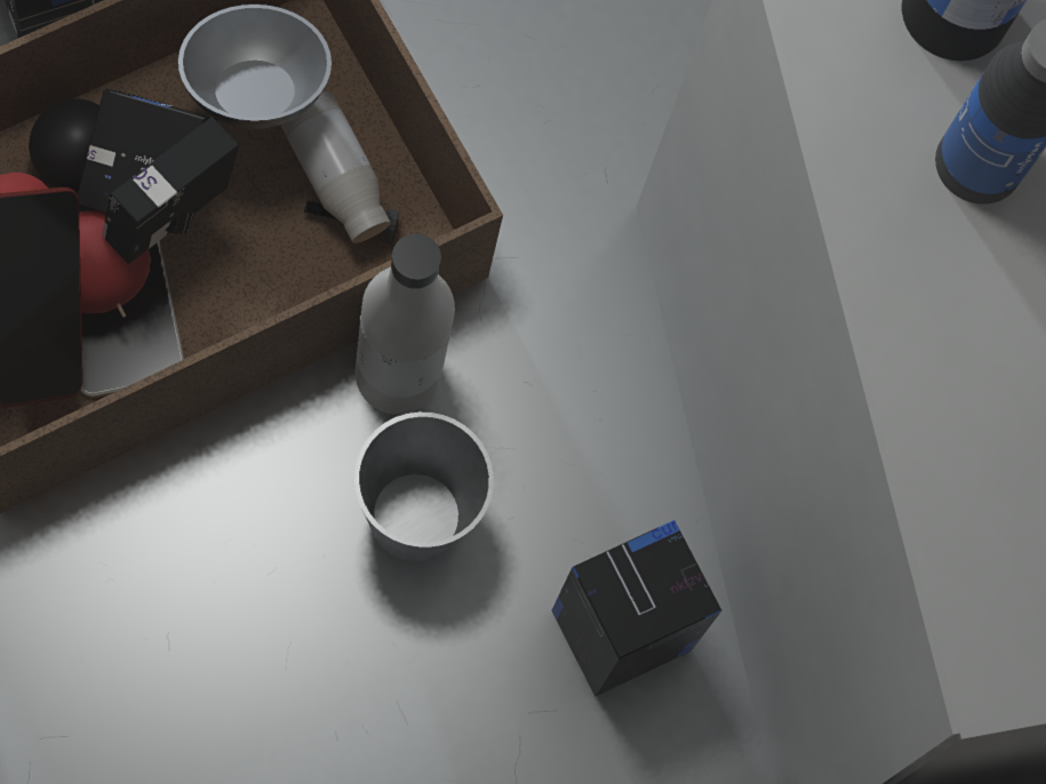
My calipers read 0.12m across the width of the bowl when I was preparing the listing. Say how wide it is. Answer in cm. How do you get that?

Physical span = 12.0 cm (from the question)
Answer: 12.0 cm
